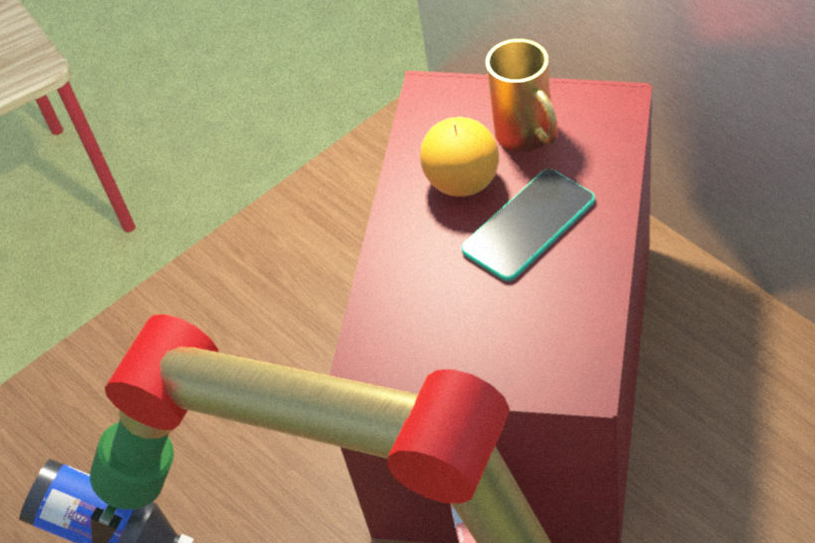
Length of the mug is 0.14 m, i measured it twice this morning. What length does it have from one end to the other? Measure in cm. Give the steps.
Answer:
True span = 14.0 cm, as given
No estimate is needed, so the answer is 14.0 cm.
